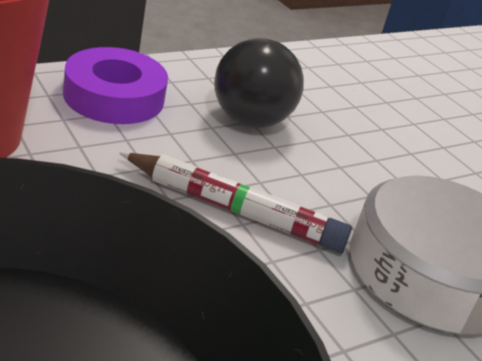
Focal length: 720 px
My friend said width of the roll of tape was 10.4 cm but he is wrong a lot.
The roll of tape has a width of 6.3 cm.
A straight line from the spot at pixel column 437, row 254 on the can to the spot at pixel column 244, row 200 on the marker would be 9.9 cm long.
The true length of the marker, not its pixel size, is 13.2 cm.
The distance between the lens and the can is 33 cm.
